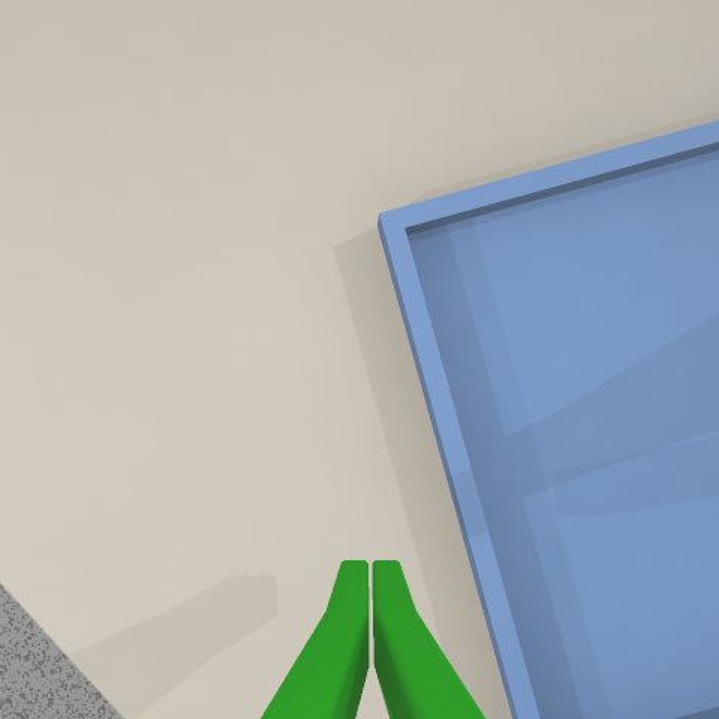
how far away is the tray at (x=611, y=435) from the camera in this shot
18.1 cm
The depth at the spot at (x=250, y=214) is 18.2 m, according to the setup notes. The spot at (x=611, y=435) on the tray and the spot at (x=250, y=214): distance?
13.5 cm
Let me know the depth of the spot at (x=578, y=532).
18.1 cm
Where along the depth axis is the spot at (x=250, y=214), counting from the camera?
That 18.2 m doesn't fit this picture. I'd estimate 18.2 cm.
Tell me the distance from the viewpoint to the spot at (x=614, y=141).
18.2 cm
